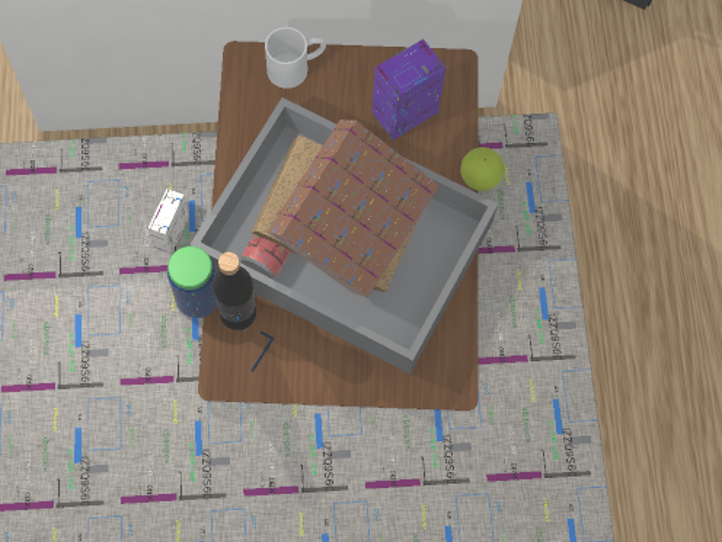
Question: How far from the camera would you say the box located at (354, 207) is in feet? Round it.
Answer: 7

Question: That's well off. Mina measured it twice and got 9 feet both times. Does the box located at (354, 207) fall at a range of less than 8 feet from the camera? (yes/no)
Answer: no

